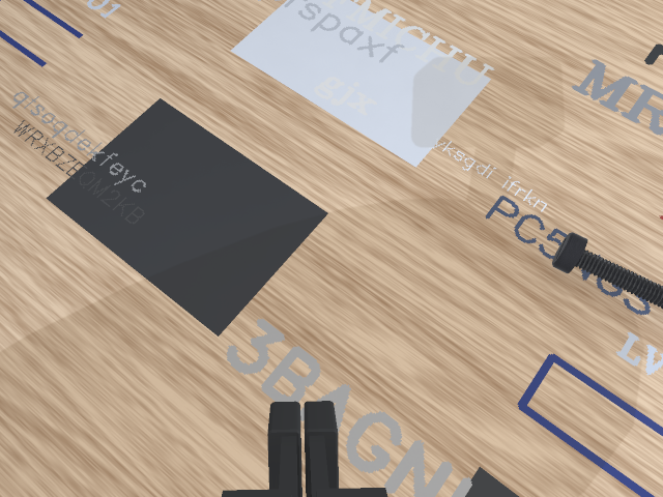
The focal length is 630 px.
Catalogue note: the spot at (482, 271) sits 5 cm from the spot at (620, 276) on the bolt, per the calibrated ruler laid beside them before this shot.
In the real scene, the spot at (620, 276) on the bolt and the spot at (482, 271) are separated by 5 cm, point to point.
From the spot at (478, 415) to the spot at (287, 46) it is 19 cm.
